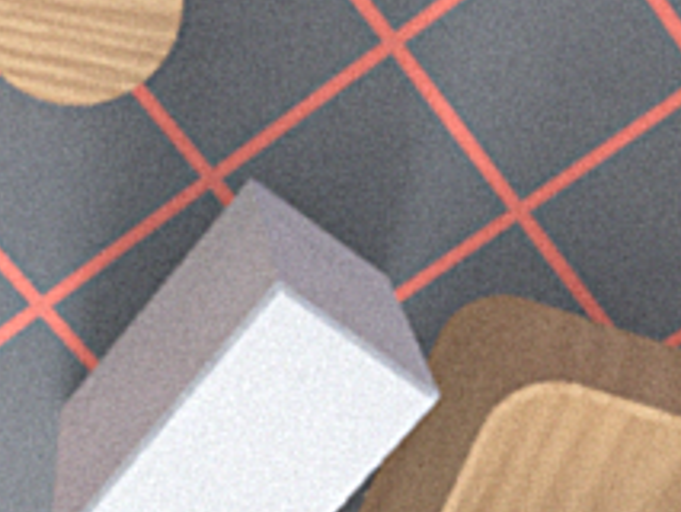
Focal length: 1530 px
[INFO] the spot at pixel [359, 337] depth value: 28.7 cm.
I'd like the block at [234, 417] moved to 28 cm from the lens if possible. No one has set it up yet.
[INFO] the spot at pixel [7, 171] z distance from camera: 32.8 cm.
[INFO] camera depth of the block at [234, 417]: 28.7 cm.
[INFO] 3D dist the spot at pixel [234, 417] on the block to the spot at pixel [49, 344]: 7.3 cm.
